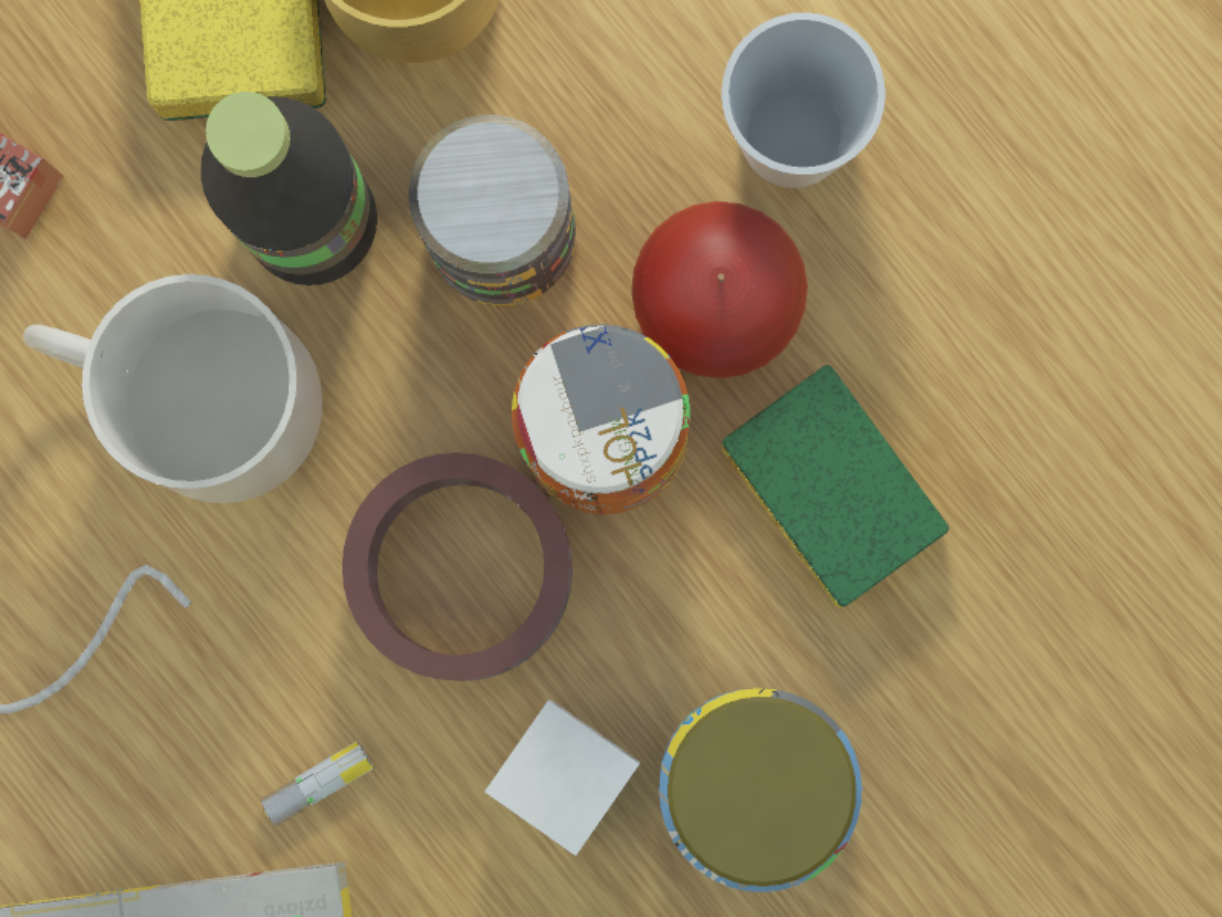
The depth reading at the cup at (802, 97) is 4.8 ft.
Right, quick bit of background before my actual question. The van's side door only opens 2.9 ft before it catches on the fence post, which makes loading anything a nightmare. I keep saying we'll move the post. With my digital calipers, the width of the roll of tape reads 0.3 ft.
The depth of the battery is 4.4 ft.
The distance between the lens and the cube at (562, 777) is 4.3 ft.
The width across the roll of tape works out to 0.3 ft.
